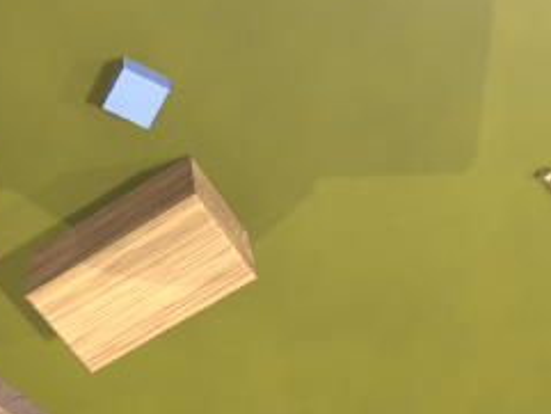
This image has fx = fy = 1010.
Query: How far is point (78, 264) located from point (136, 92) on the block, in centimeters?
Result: 7.4
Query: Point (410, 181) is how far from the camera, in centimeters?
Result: 45.7
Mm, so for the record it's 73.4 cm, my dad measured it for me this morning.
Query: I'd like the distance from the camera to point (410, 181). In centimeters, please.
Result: 73.4
